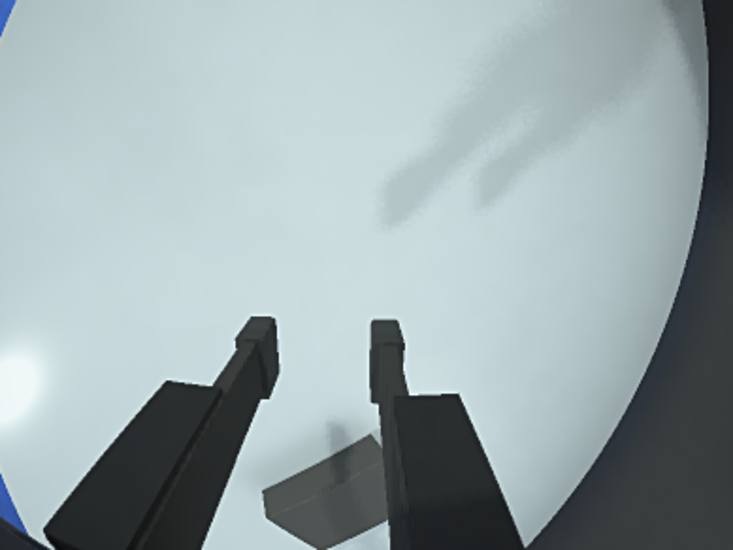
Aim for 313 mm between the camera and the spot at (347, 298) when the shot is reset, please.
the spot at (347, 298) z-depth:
192 mm
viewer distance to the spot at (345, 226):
180 mm
